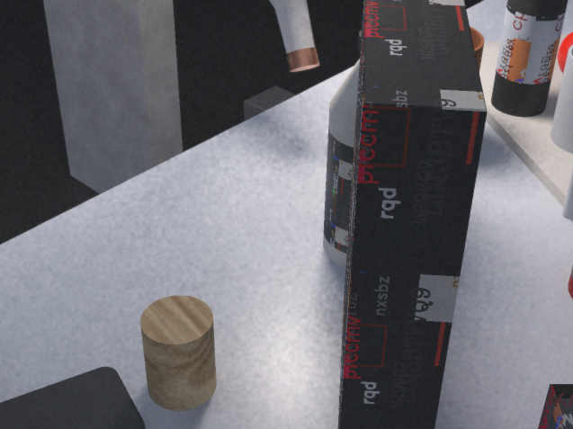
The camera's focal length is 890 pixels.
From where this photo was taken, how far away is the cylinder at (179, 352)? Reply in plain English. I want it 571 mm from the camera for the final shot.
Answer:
It's roughly 596 mm from the lens.
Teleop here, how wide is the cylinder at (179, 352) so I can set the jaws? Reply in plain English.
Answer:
I'd estimate 48 mm.
